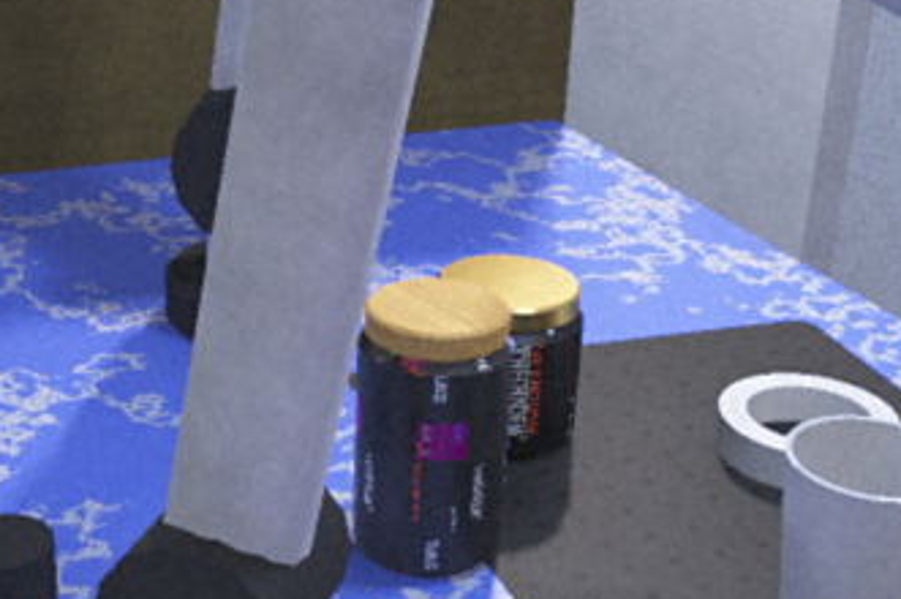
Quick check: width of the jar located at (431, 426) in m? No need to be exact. 0.07 m.
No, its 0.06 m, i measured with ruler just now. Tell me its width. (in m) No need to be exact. 0.06 m.
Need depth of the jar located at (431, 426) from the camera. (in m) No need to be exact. 0.67 m.
